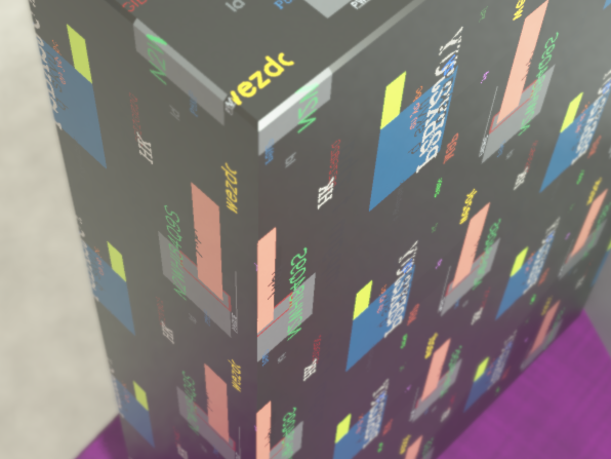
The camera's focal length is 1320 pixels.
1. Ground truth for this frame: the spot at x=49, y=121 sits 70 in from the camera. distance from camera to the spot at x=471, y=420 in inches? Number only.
20
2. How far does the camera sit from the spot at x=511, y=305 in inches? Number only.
16.7
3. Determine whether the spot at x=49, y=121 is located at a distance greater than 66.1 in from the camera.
yes
